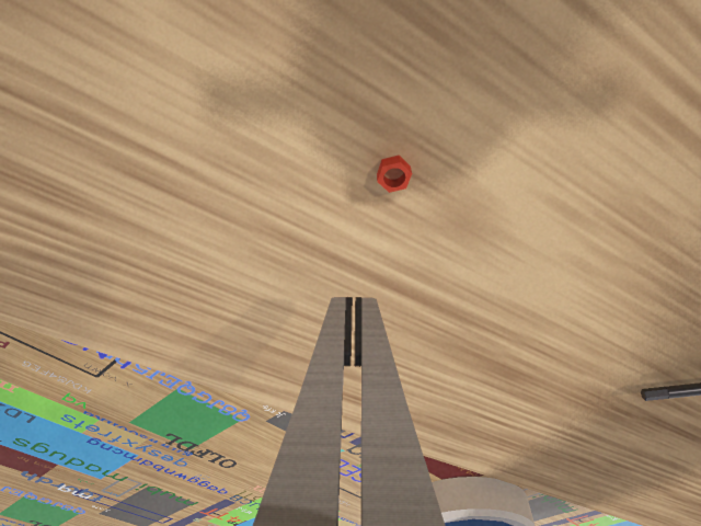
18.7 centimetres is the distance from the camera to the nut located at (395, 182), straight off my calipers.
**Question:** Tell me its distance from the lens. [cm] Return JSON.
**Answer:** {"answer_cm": 18.7}

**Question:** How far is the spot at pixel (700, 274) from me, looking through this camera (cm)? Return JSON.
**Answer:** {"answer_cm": 22.4}

